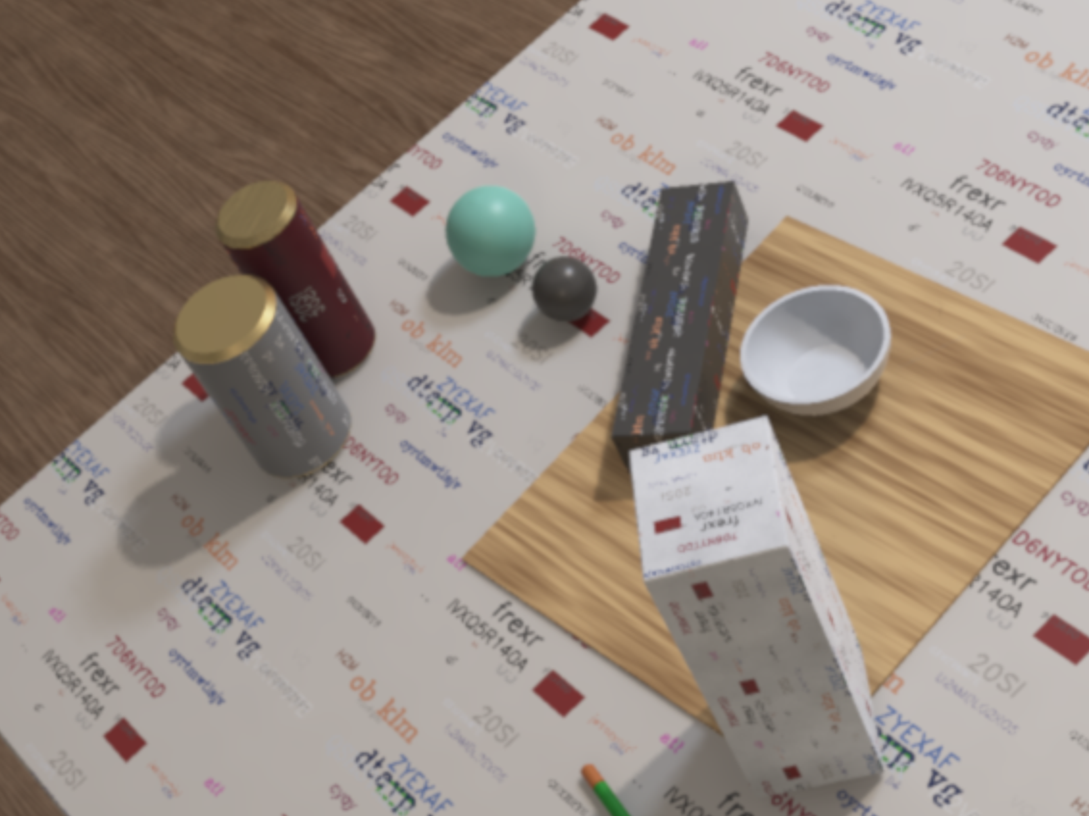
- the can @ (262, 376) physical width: 0.2 feet
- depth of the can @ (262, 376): 4.1 feet
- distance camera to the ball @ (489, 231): 4.3 feet
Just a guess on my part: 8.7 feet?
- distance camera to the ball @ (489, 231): 4.3 feet
